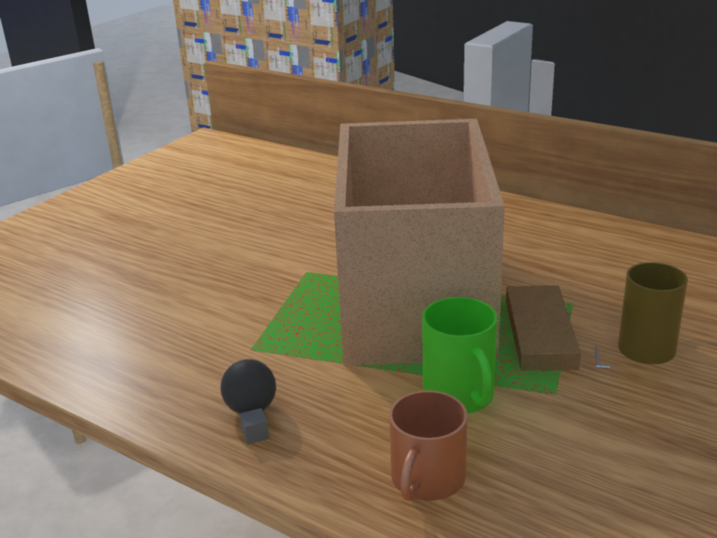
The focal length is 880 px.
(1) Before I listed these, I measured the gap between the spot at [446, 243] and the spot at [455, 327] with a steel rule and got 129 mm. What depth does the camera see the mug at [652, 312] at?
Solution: Depth: 1285 mm.
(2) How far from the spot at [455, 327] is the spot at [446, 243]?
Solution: 129 mm, going by the figure you gave.
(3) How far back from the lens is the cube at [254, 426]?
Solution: The camera is 1197 mm from the cube at [254, 426].
